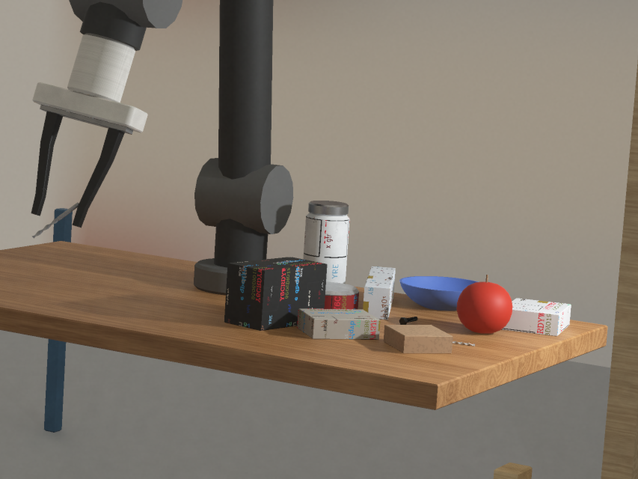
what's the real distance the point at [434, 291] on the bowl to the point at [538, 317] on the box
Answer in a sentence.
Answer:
From the point at [434, 291] on the bowl to the point at [538, 317] on the box it is 17 centimeters.
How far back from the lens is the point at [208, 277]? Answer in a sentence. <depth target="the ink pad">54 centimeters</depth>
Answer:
The camera is separated from the point at [208, 277] by 277 centimeters.
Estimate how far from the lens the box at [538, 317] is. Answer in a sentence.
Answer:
Relative to the camera, the box at [538, 317] sits at a depth of 262 centimeters.
